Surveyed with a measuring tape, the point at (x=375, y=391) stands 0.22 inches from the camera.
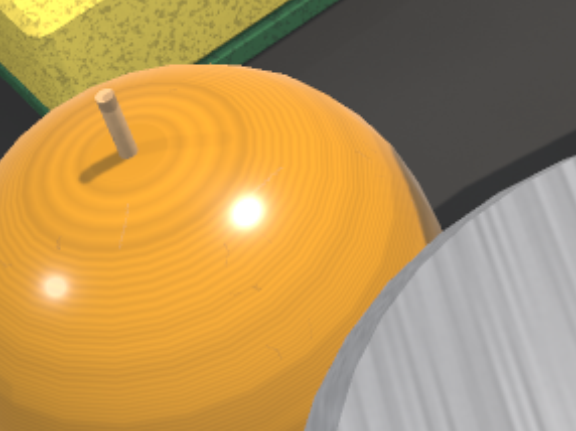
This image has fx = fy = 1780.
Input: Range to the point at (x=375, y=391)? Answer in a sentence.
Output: Roughly 4.8 inches. The 0.22 inches figure must have the wrong number or unit.
